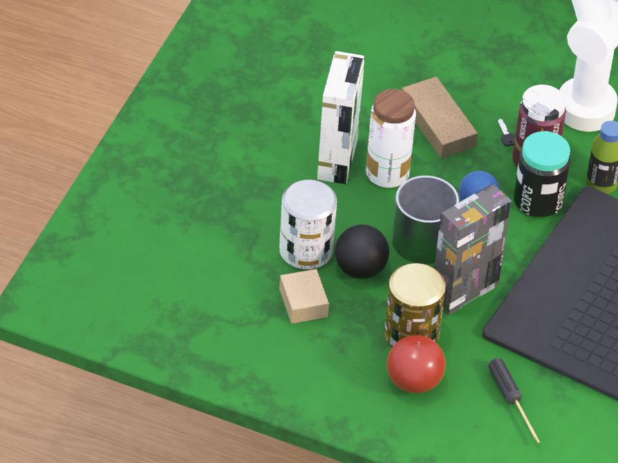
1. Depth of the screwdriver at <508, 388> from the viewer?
About 375 centimetres from the camera.
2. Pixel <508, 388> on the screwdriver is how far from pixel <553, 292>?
It's about 19 centimetres.
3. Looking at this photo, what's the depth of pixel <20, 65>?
About 518 centimetres from the camera.
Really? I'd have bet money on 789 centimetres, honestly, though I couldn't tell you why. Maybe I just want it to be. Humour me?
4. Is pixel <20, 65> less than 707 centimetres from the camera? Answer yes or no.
yes
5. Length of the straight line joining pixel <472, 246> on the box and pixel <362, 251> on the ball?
roughly 16 centimetres
